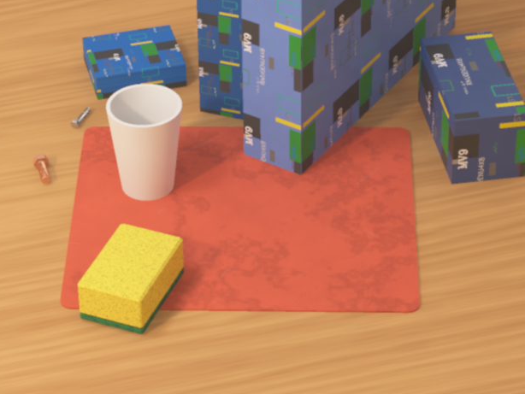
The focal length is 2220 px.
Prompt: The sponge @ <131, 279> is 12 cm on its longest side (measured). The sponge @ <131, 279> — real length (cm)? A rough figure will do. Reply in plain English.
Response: From what you told me, 12 cm.

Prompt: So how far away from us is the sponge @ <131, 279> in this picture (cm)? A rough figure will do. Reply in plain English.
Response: That's 231 cm.

